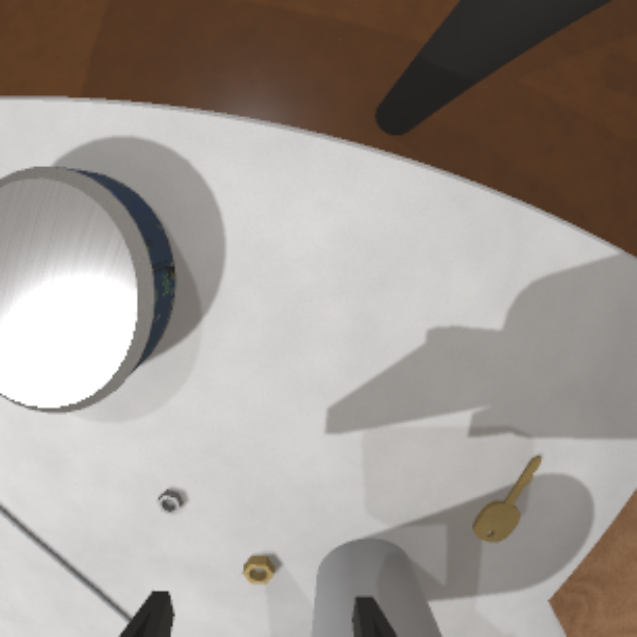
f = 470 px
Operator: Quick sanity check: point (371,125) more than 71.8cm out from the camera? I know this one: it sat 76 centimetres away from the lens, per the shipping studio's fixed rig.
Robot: Yes
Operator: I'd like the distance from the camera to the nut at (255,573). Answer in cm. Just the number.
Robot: 14.9
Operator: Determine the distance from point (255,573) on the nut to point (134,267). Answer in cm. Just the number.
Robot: 11.5
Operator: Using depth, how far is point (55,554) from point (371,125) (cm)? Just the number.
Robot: 76.9
